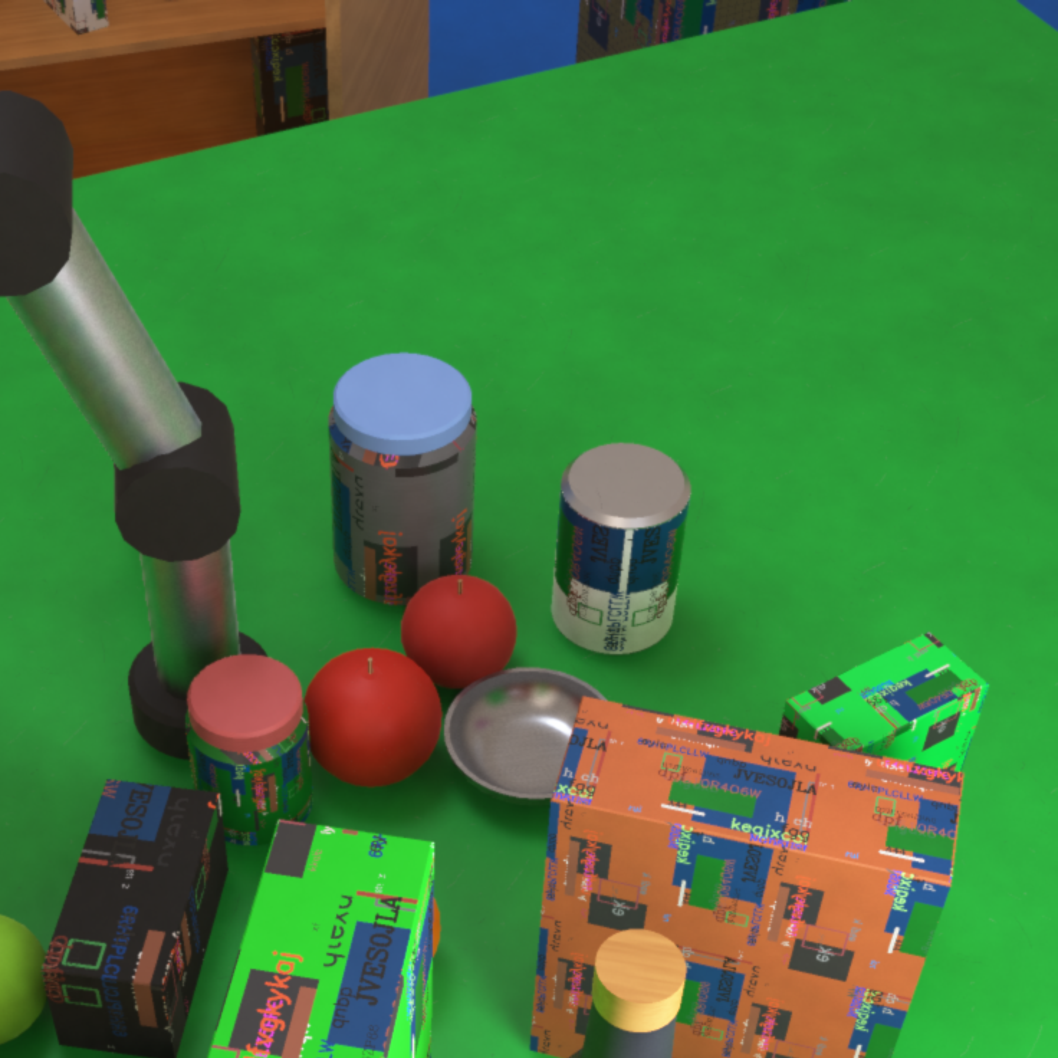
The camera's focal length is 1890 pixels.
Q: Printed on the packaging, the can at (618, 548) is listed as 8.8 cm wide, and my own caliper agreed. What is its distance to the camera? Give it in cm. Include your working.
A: Actual size ≈ 8.8 cm (given)
Edges: (557, 540), (681, 557)
Size in the image = sqrt((681 - 557)^2 + (557 - 540)^2) = 125 px
Distance = focal length * actual size / size in the image = 1890 * 8.8 / 125 = 133.1 cm
